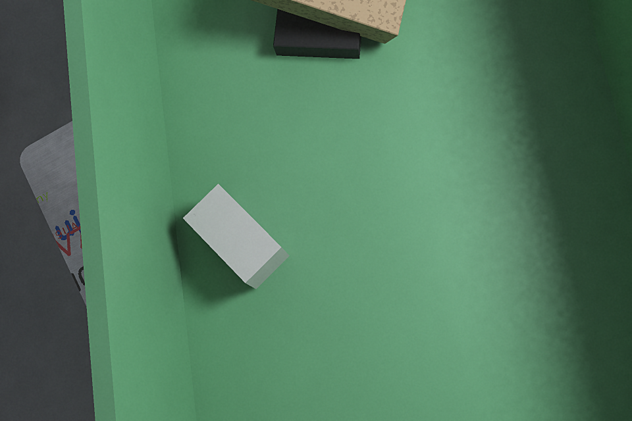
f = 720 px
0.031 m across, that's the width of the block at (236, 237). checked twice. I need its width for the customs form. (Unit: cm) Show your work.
Real size: about 3.1 cm (given)
No estimate is needed, so the answer is 3.1 cm.
